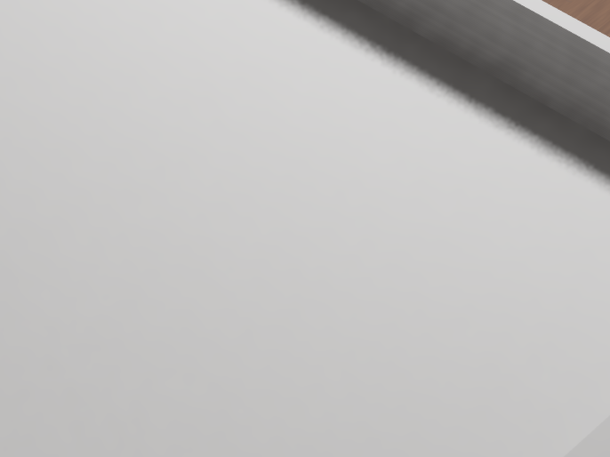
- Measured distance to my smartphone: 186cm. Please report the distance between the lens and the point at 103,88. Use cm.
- 64.7 cm.
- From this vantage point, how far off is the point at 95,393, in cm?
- 55.2 cm.
